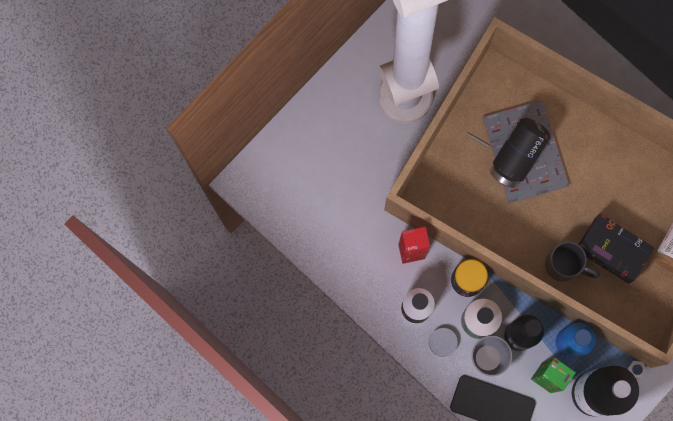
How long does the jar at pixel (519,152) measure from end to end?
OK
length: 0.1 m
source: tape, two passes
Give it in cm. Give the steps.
Real size = 10.0 cm (from the question)
There's nothing to calculate: the length is 10.0 cm.
